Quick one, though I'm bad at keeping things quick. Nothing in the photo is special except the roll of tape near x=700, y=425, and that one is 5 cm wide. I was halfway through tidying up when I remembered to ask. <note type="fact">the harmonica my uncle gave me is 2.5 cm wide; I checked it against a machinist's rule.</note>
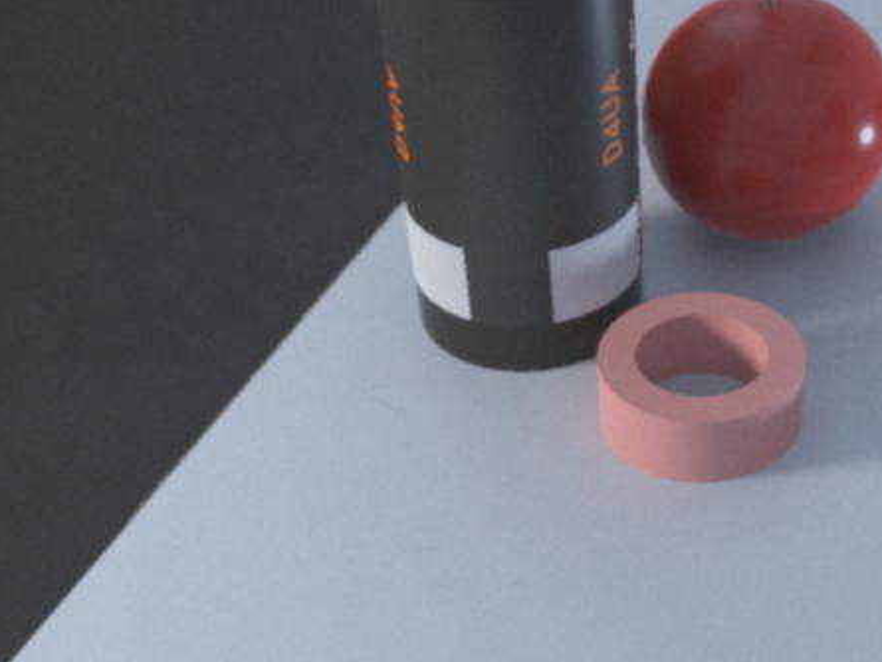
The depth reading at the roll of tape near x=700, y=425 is 42 cm.
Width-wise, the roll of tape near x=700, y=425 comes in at 5 cm.
